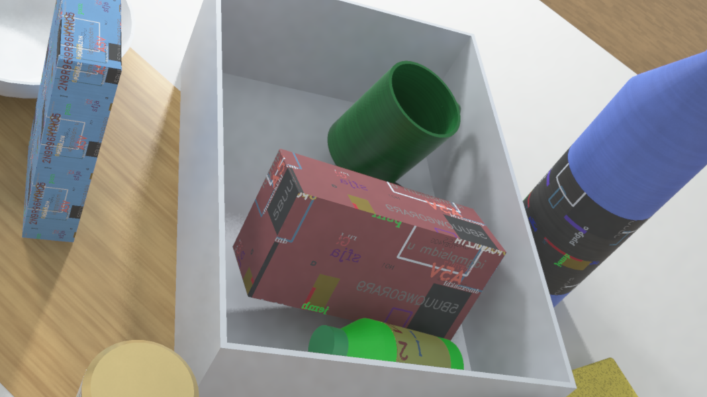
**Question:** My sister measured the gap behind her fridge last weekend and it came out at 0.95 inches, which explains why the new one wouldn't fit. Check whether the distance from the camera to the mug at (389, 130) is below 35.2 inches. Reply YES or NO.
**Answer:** YES

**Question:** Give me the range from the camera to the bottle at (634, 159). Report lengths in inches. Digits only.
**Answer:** 26.1

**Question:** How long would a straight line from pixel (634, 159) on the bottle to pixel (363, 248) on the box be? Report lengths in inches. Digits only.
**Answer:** 8.6

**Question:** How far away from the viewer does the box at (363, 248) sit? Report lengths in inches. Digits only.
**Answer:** 25.2

